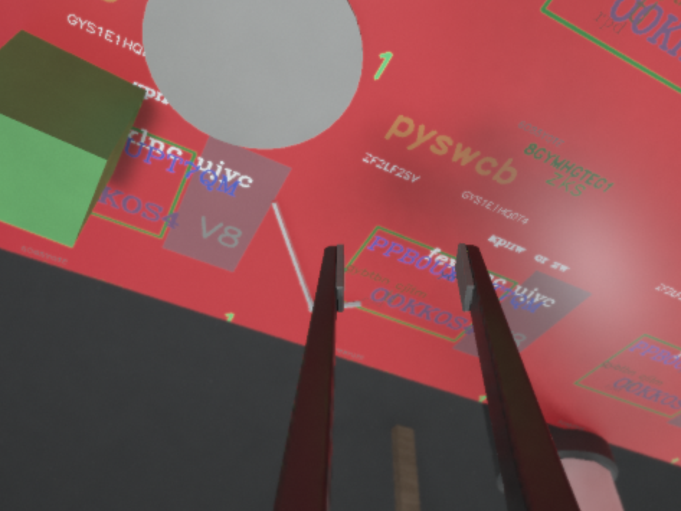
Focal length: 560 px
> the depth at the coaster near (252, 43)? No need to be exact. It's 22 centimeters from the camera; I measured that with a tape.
22 centimeters
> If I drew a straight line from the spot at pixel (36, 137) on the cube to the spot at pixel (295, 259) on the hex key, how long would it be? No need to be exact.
15 centimeters
